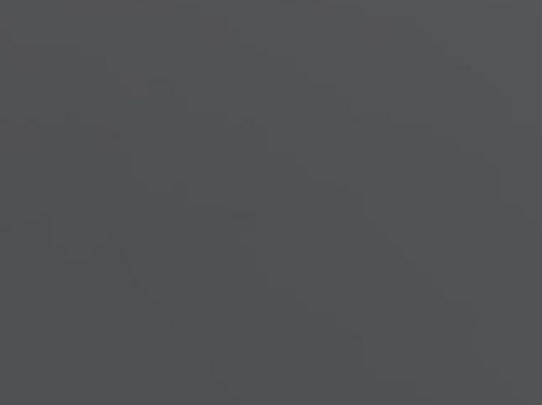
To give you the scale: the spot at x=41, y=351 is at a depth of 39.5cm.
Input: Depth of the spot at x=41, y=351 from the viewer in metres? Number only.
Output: 0.395
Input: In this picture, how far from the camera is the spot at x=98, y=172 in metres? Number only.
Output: 0.354
